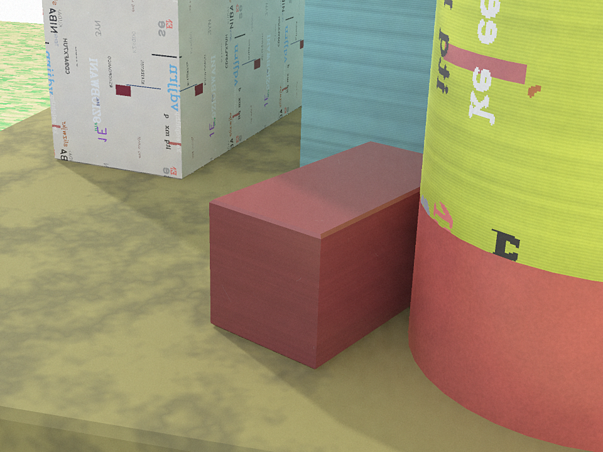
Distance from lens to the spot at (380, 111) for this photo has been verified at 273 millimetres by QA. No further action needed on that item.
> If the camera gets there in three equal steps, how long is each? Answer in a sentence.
Going by the figure you gave, it's 91 millimetres.
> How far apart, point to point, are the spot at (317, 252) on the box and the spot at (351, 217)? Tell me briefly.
Straight line: 13 millimetres.
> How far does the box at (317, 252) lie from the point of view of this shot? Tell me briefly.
174 millimetres from the camera.
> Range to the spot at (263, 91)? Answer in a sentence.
The camera is 352 millimetres from the spot at (263, 91).
